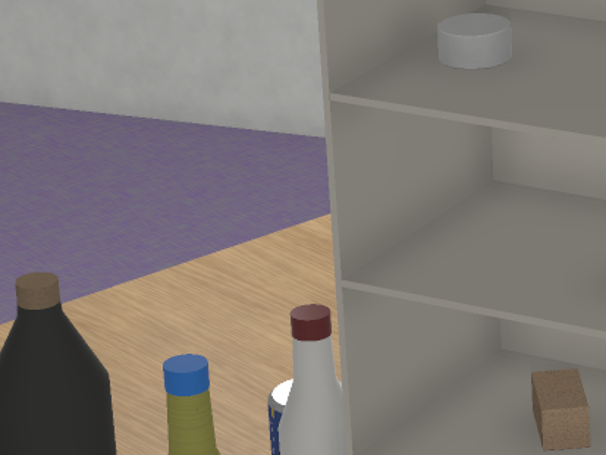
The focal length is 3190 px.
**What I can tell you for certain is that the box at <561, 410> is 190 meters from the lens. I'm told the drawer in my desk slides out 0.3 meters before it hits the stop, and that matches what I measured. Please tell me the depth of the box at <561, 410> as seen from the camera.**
About 2.3 meters, going by the photo. Is 190 meters a typo?

